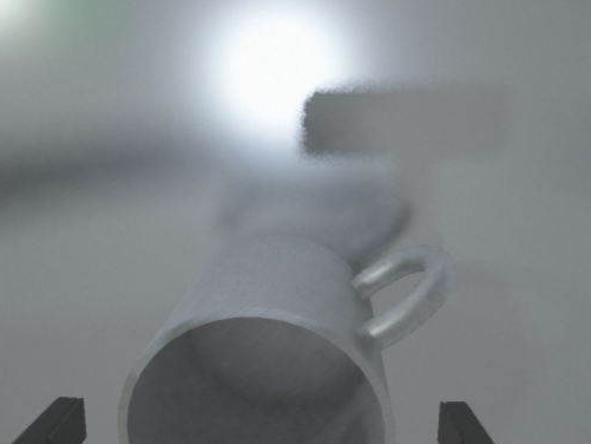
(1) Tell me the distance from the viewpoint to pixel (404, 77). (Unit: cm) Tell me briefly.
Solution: Somewhere near 19.4 cm.
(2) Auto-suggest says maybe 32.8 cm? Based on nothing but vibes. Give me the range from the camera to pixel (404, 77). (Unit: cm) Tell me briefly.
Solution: I'd estimate 19.4 cm.
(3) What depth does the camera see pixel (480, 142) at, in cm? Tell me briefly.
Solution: Maybe 19.8 cm.
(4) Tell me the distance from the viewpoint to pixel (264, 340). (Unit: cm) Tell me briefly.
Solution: 22.2 cm, roughly.
